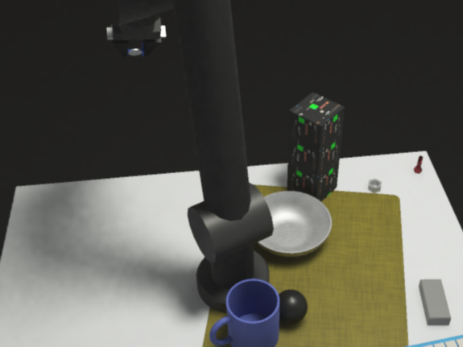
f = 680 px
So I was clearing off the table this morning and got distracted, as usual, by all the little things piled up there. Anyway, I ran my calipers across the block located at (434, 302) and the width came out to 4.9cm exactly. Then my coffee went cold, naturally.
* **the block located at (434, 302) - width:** 4.9cm.
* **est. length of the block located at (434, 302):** 9.7cm.
